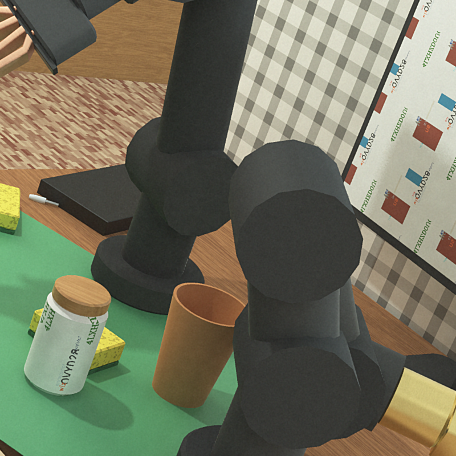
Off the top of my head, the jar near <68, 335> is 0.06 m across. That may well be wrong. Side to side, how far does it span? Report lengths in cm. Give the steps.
Depth ≈ 137.6 cm
Opposite edges: (37, 325), (97, 345)
Apparent span = √((97 - 37)² + (345 - 325)²) = 63 px
Focal length ≈ 1390 px
Real span = depth · apparent span / focal length = 137.6 · 63 / 1390 = 6.2 cm
